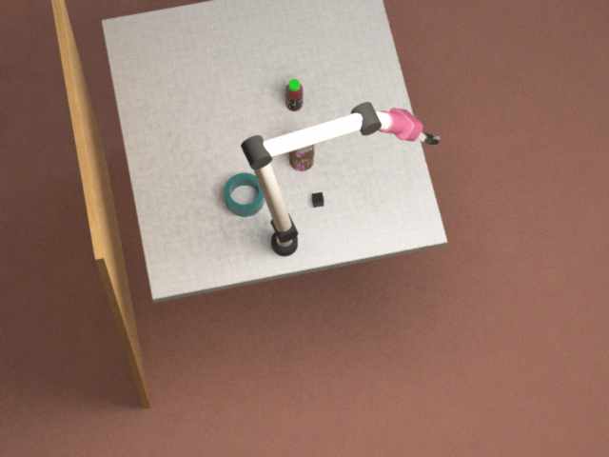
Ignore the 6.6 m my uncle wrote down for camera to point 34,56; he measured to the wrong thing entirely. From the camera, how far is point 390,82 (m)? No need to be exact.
~4.1 m
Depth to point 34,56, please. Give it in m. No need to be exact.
~5.1 m
